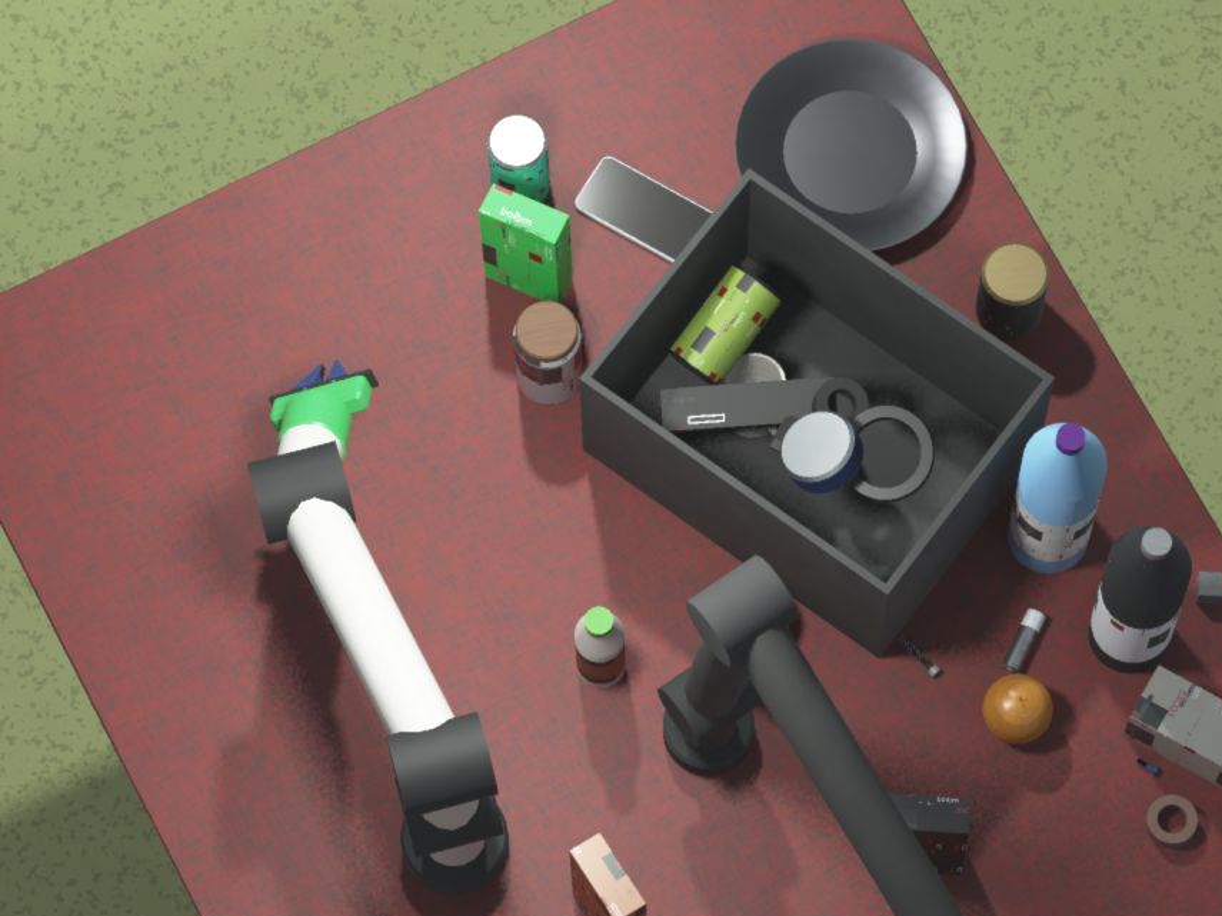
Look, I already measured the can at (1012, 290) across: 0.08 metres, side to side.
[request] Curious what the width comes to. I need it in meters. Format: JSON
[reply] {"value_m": 0.08}
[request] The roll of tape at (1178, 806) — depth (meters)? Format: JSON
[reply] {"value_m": 5.56}
